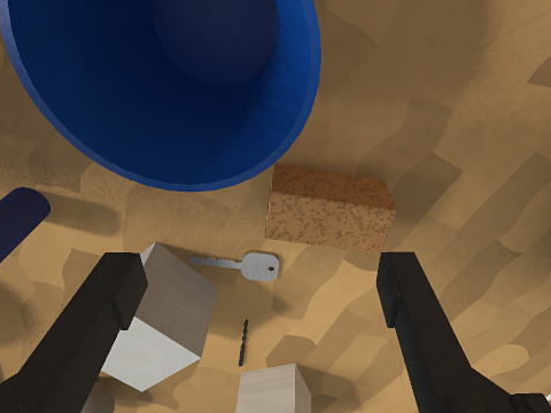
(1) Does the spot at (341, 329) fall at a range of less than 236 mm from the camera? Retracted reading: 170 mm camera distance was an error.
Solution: No.
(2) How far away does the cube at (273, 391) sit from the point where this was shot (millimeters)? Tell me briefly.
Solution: In camera coordinates, the cube at (273, 391) has a depth of 291 mm.
